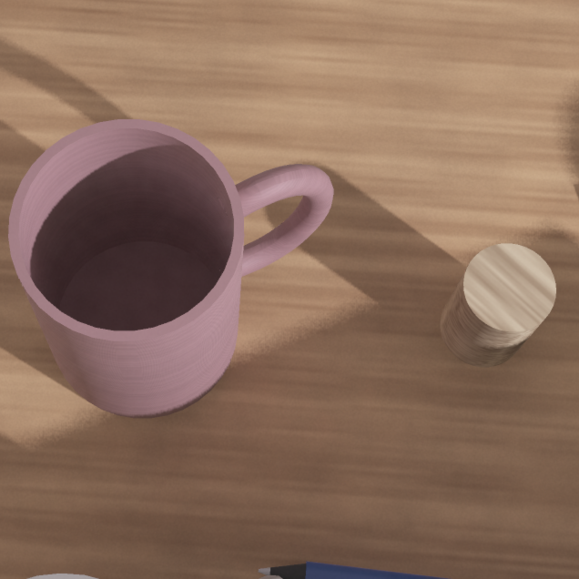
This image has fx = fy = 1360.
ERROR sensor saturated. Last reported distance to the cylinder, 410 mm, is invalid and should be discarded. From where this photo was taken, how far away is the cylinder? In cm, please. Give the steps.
Physical size ≈ 2.9 cm
Edges: (459, 280), (534, 330)
Size in the image = sqrt((534 - 459)^2 + (330 - 280)^2) = 90 px
Distance = focal length * physical size / size in the image = 1360 * 2.9 / 90 = 43.8 cm
